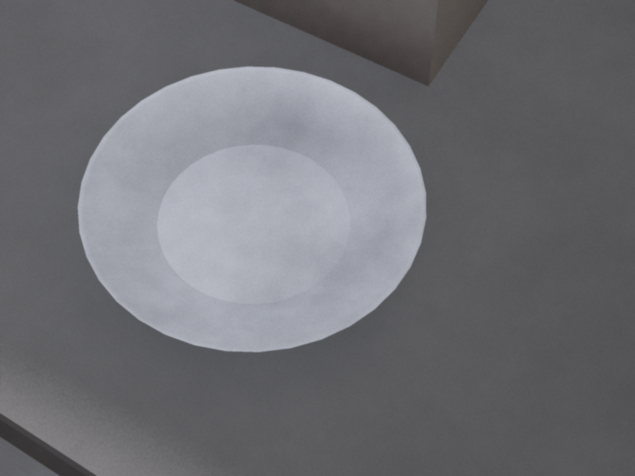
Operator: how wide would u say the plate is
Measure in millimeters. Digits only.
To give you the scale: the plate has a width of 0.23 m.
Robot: 230
